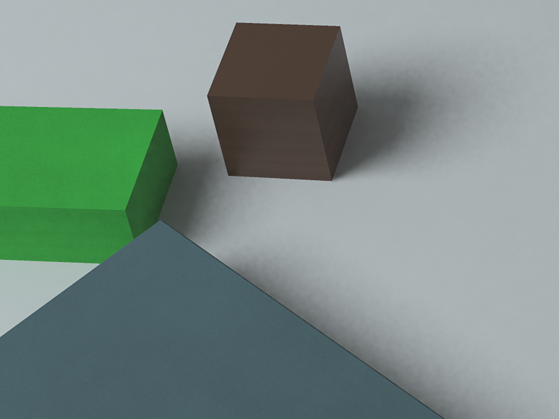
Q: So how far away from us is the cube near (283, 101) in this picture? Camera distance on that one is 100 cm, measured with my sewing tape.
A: 100 cm
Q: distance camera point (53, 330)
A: 95.5 cm
